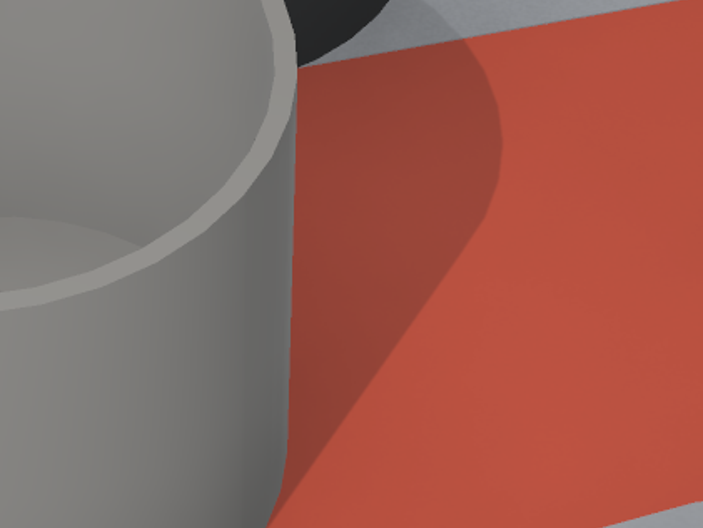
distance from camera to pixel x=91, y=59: 17.9 in
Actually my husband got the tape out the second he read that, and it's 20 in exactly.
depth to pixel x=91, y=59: 20 in
